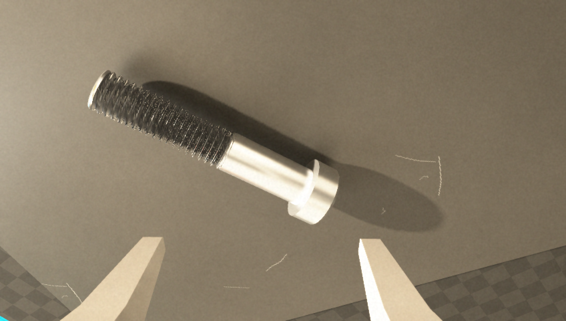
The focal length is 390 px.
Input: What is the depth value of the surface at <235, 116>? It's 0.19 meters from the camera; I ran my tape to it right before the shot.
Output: 0.19 meters.
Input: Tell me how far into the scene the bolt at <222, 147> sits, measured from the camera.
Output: About 0.175 meters.
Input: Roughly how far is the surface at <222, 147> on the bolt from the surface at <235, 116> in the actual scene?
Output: About 0.022 meters.
